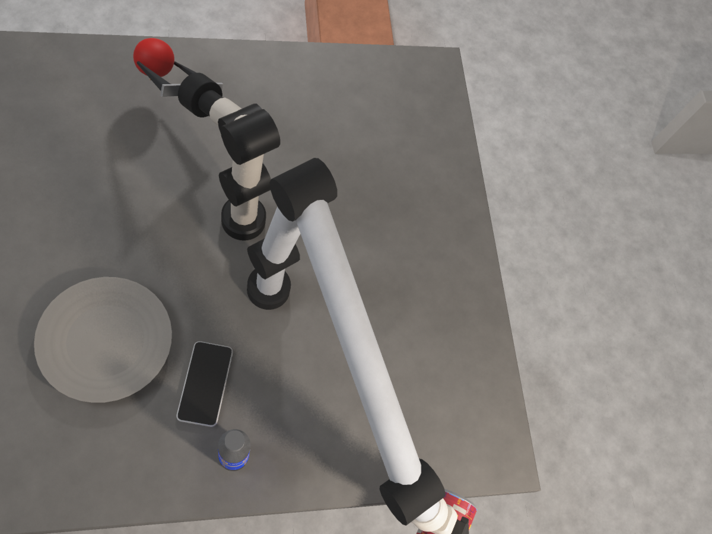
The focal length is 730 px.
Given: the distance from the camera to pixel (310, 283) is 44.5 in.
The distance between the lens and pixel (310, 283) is 44.5 in.
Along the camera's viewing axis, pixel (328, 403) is 41.7 in out.
